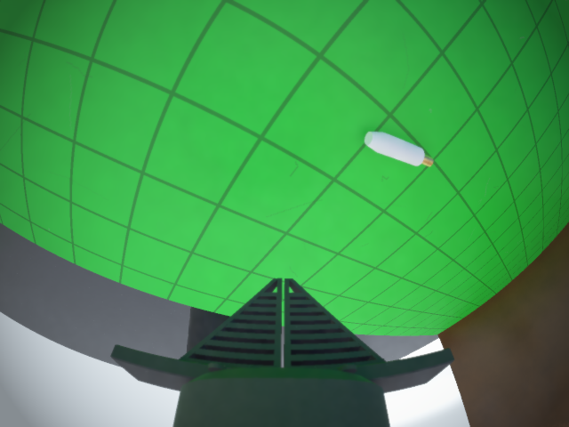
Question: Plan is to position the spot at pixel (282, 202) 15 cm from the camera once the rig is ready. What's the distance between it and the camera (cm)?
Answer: 12.8 cm

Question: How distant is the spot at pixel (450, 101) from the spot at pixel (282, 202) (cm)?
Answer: 10.7 cm

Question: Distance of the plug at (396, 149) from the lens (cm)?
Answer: 10.2 cm

